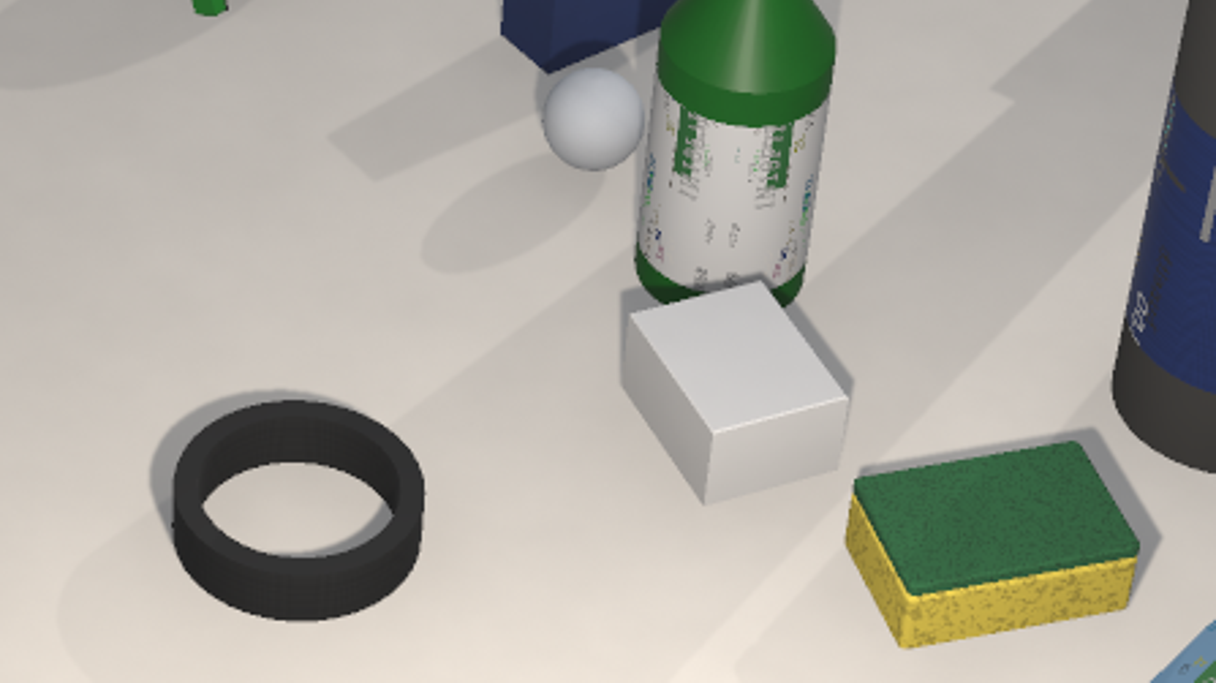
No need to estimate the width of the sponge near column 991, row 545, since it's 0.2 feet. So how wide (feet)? 0.2 feet.
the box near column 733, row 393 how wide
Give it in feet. About 0.2 feet.
